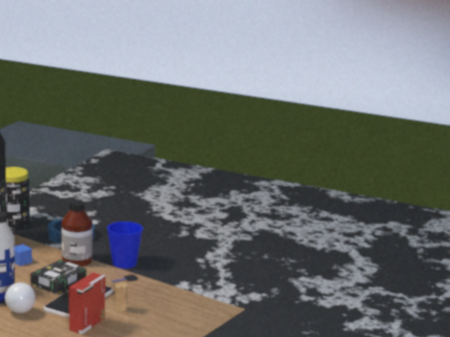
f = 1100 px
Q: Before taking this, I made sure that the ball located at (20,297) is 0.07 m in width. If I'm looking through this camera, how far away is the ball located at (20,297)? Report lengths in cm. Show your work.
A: True size ≈ 7.0 cm (from the question)
Endpoints: (5, 298), (35, 298)
Apparent size = 35 − 5 = 30 px
Distance = focal length × true size / apparent size = 1100 × 7.0 / 30 = 256.7 cm
